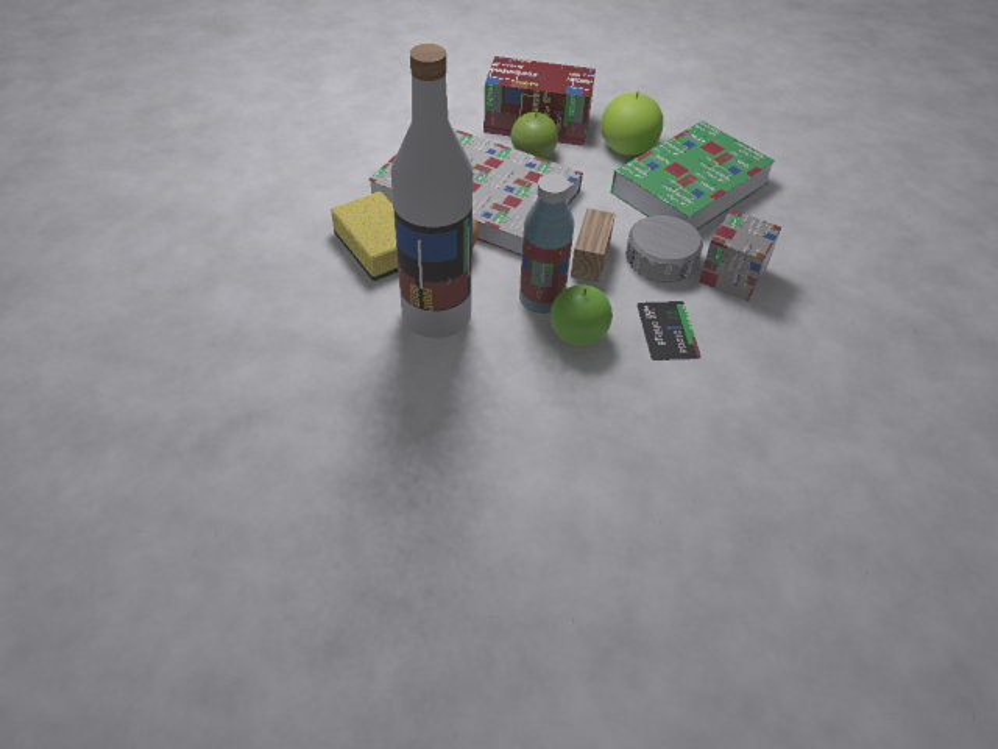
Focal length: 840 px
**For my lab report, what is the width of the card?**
5.2 cm.

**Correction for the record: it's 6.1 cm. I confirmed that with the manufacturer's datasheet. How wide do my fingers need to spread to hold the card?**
6.1 cm.

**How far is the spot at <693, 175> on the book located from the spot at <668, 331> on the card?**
28.7 cm.

